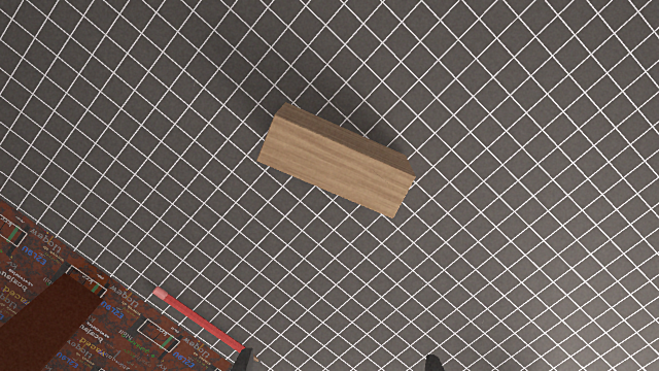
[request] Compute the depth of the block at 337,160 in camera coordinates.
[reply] 325 millimeters
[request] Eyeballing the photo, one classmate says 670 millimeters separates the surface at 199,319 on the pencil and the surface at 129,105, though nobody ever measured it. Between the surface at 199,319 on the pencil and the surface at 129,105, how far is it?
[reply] 234 millimeters
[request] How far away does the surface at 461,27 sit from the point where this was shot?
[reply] 347 millimeters
